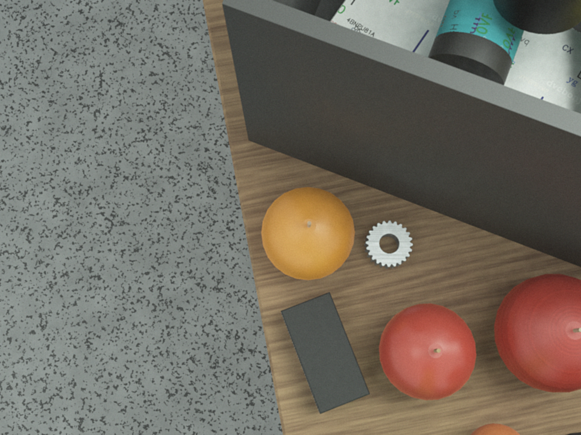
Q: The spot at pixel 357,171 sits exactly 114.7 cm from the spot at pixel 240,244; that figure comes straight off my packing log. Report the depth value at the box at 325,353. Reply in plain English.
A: Seen from the camera, the box at 325,353 lies at a depth of 62.9 cm.
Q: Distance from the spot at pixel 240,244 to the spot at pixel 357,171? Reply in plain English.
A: From the spot at pixel 357,171 to the spot at pixel 240,244 it is 114.7 cm.
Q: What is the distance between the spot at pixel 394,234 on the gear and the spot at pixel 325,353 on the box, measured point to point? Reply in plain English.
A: The distance from the spot at pixel 394,234 on the gear to the spot at pixel 325,353 on the box is 12.1 cm.
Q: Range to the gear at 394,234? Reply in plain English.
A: The gear at 394,234 sits 65.9 cm from the camera.
